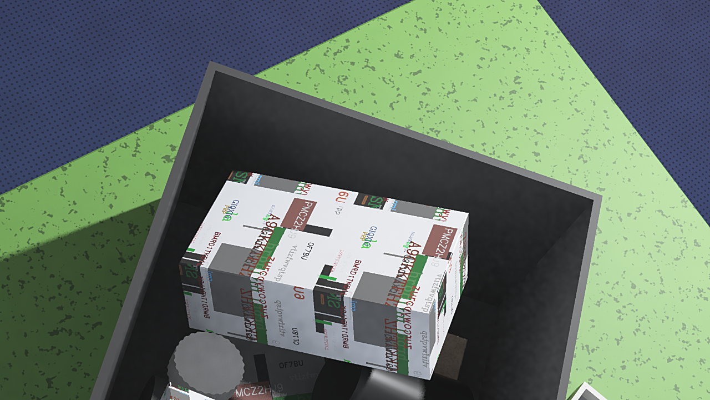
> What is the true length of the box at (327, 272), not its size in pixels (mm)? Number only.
191
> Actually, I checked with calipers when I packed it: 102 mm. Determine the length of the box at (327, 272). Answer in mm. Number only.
102
